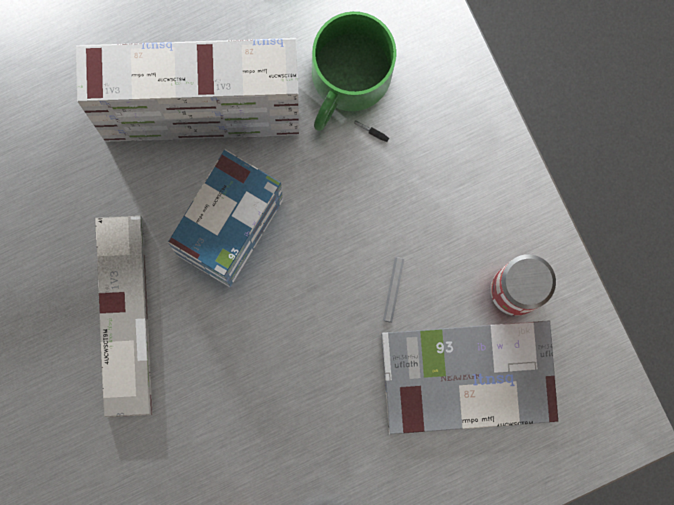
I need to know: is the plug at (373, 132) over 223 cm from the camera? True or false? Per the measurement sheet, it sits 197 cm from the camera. false
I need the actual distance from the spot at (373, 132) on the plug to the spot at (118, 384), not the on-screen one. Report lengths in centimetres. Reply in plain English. Straight line: 31 cm.
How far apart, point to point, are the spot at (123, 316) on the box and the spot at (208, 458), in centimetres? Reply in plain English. 15 cm
